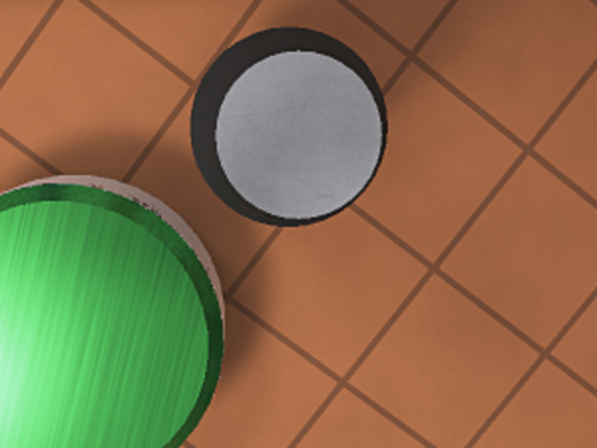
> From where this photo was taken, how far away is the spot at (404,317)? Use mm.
293 mm.
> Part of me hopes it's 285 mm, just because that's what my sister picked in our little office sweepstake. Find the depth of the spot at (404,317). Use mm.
293 mm.
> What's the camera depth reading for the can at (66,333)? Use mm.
251 mm.
